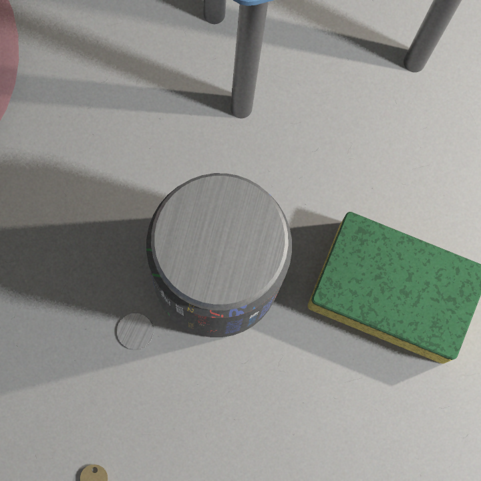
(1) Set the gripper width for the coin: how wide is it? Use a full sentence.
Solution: Width-wise, the coin comes in at 24 millimetres.
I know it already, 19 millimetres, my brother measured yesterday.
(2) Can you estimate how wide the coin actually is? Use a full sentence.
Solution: Edge to edge, the coin spans 19 millimetres.
